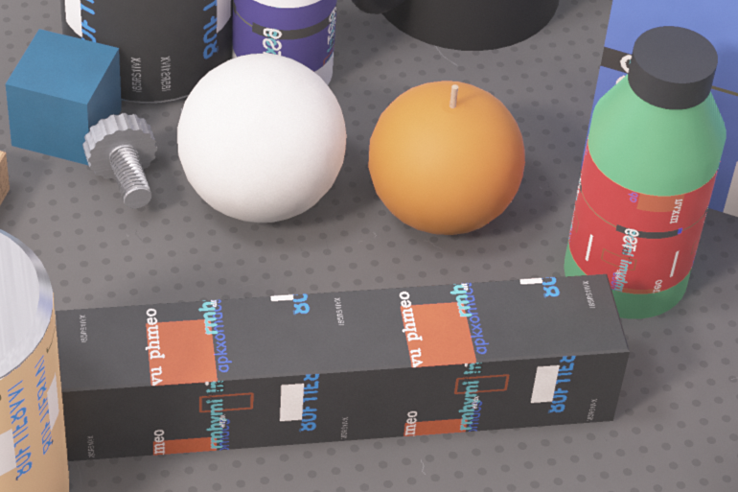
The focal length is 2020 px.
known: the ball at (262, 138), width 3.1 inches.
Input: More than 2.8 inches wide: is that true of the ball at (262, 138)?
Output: yes
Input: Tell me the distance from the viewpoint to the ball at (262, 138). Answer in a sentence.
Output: That's 36.4 inches.
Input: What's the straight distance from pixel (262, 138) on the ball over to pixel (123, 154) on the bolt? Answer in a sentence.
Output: It comes to 3.4 inches.
